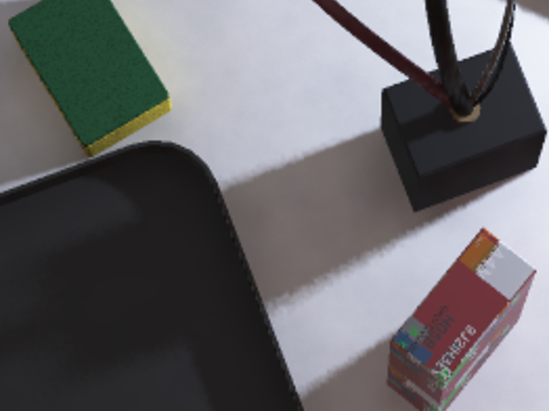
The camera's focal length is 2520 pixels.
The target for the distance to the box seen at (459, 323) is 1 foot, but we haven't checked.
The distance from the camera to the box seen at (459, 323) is 4.9 feet.
